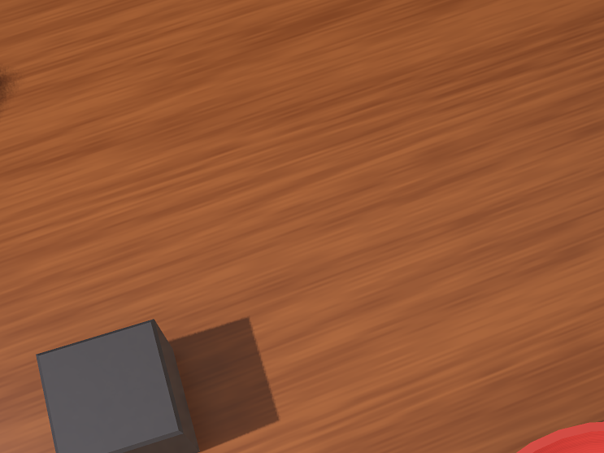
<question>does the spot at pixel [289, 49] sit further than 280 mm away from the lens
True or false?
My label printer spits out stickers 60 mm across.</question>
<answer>true</answer>
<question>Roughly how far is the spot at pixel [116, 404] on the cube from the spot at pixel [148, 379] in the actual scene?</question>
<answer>13 mm</answer>
